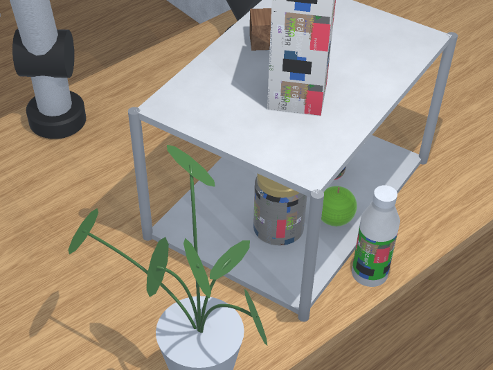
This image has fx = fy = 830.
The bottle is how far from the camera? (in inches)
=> Depth: 43.5 inches.
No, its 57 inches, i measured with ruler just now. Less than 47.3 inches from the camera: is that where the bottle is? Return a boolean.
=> False
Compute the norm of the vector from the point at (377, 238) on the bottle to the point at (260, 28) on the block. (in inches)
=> It comes to 16.6 inches.
